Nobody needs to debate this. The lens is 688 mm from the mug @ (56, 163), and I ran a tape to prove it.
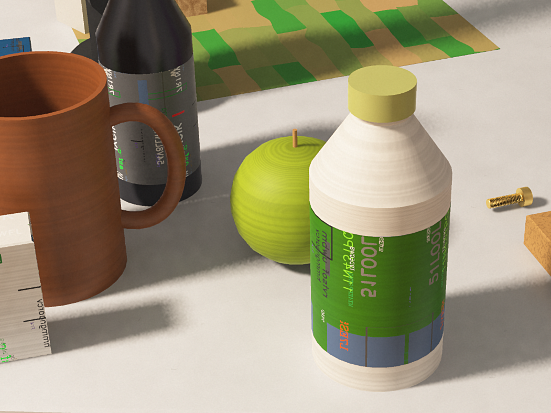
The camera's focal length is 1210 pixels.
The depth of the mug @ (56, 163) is 688 mm.
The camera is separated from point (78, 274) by 731 mm.
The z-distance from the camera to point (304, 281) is 751 mm.
